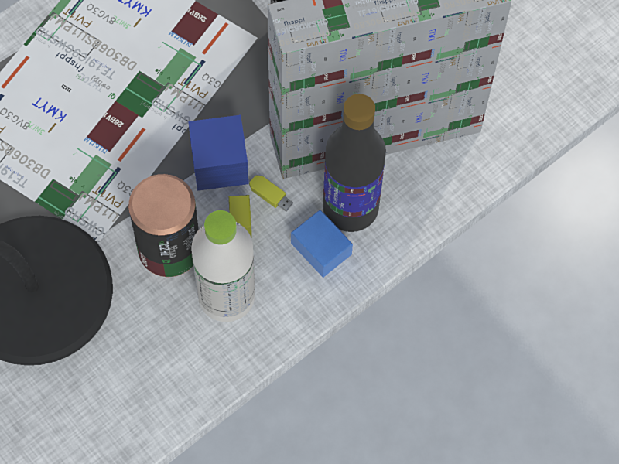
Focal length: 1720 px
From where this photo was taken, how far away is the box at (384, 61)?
~1.66 m
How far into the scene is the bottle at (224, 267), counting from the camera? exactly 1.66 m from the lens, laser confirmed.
1.66 m
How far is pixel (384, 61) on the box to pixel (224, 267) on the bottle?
~0.25 m
